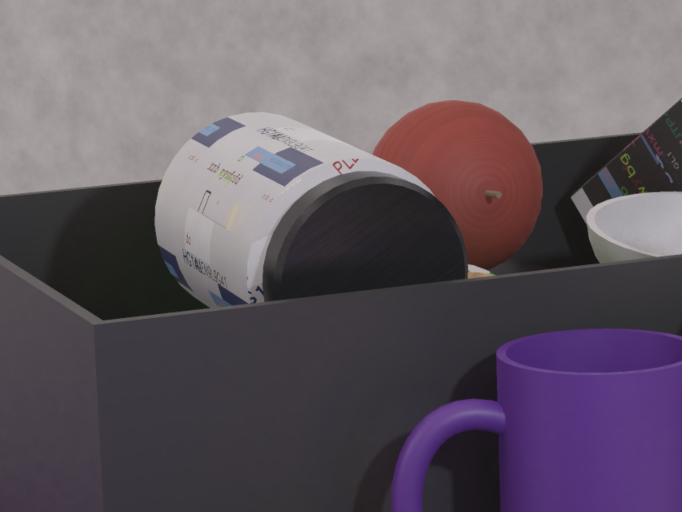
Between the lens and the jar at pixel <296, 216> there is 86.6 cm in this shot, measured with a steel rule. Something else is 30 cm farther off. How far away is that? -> 116.6 cm.
